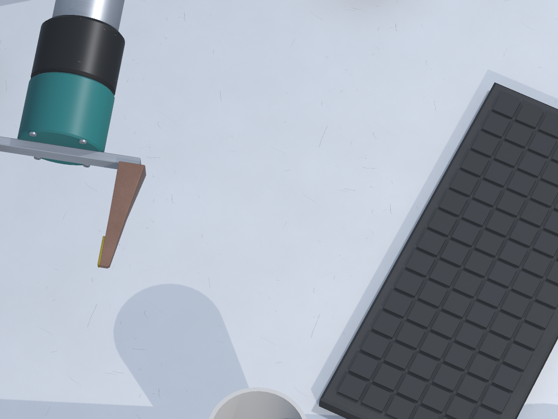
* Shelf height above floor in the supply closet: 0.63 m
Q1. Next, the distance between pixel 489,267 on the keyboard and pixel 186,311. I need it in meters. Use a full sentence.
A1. A string stretched from pixel 489,267 on the keyboard to pixel 186,311 would measure 0.22 m.

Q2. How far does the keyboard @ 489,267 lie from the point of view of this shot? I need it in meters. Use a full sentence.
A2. In camera coordinates, the keyboard @ 489,267 has a depth of 2.42 m.

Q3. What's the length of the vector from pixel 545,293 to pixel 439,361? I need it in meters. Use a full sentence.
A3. From pixel 545,293 to pixel 439,361 it is 0.1 m.

